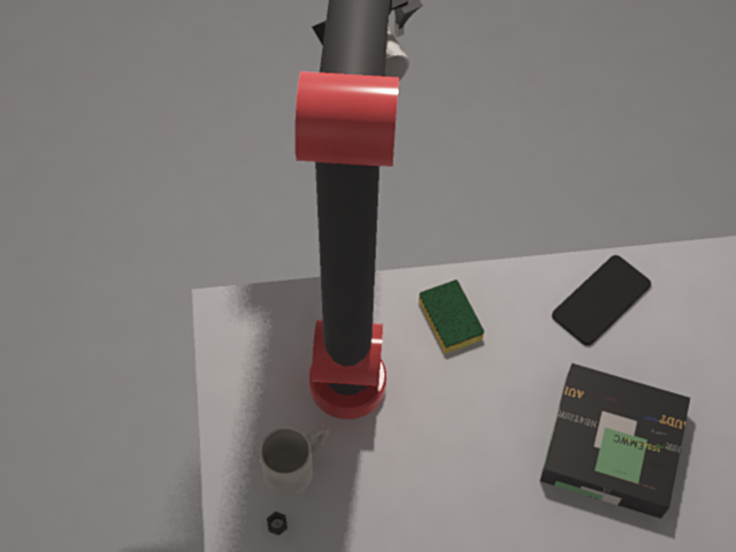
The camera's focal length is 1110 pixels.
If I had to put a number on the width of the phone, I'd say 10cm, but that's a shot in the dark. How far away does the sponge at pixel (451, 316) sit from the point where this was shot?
That's 163cm.
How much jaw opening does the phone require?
7cm
